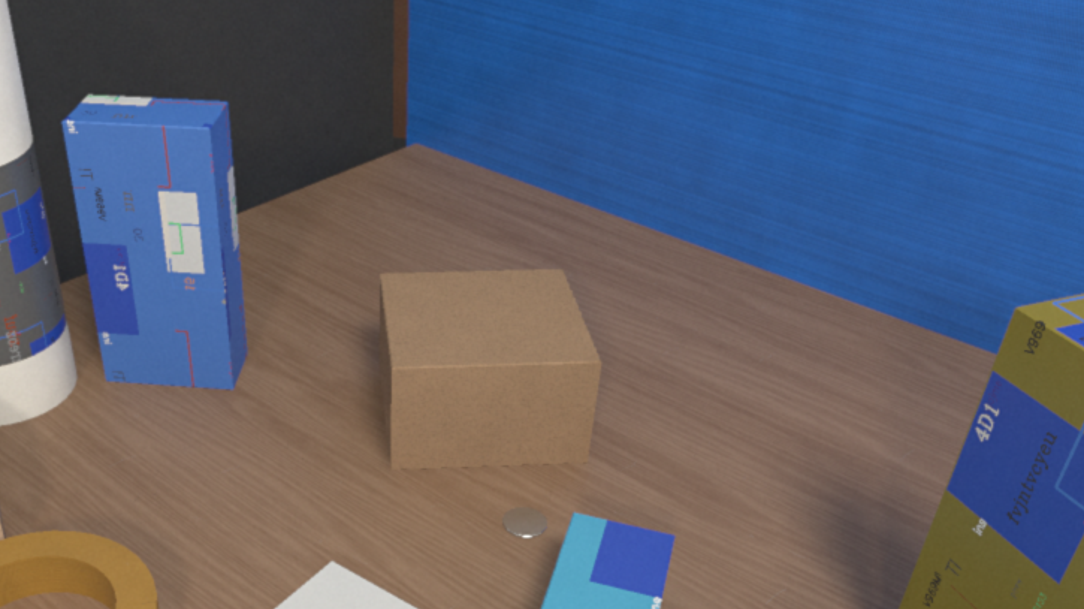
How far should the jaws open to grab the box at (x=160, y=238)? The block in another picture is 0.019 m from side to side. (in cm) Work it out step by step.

Depth ≈ 63.4 cm
Endpoints: (85, 249), (237, 237)
Apparent size = √((237 − 85)² + (249 − 237)²) = 152 px
Focal length ≈ 1100 px
Physical size = depth × apparent size ÷ focal length = 63.4 × 152 ÷ 1100 = 8.8 cm
